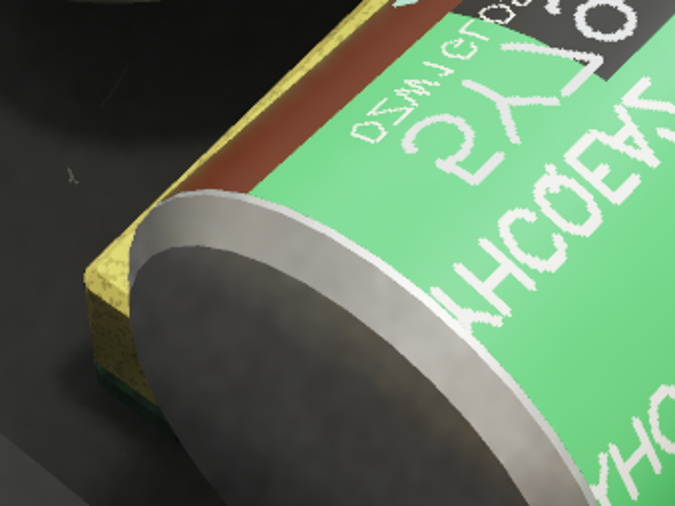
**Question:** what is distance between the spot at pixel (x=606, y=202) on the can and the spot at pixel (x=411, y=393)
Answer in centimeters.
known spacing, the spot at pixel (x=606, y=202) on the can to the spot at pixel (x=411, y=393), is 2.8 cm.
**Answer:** 2.8 cm

